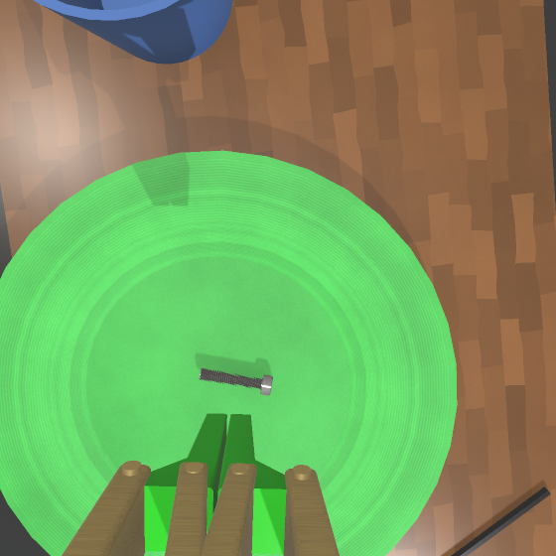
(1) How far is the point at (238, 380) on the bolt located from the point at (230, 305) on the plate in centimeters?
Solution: Approx. 3.5 cm
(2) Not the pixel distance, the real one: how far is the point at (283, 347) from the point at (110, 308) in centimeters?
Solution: Approx. 8.3 cm
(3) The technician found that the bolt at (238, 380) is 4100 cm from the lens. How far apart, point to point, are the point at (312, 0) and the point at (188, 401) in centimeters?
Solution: Approx. 19.5 cm
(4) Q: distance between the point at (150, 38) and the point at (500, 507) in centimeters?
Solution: Approx. 26.3 cm
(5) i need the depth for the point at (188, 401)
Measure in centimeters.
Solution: Approx. 24.8 cm
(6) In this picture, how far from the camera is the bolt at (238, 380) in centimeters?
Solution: That 4100 cm doesn't fit this picture. I'd estimate 24.1 cm.
